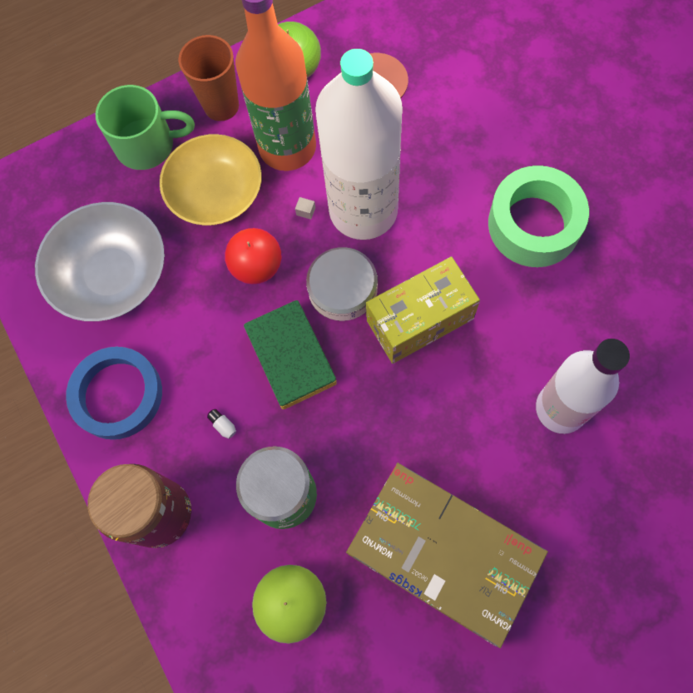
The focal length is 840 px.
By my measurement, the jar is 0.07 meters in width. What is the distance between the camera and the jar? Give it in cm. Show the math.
True size ≈ 7.0 cm (given)
Opposite edges: (122, 541), (156, 473)
Apparent size = √((156 - 122)² + (541 - 473)²) = 76 px
Depth = focal length × true size / apparent size = 840 × 7.0 / 76 = 77.4 cm
